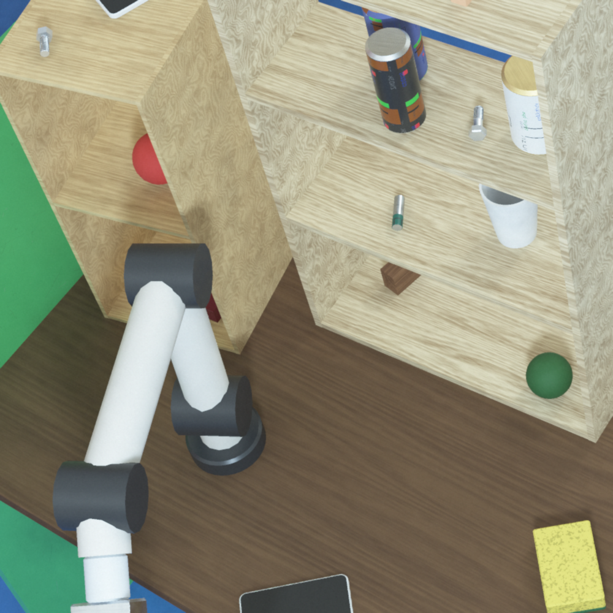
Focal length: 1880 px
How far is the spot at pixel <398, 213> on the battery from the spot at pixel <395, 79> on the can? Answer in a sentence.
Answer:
My estimate is 0.34 m.
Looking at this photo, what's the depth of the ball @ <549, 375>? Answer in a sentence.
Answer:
The depth is 2.53 m.
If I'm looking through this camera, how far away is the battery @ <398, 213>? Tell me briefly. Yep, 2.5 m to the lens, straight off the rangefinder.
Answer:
2.5 m, going by the figure you gave.
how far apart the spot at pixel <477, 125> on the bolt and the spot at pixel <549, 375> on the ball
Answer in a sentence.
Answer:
It comes to 0.46 m.
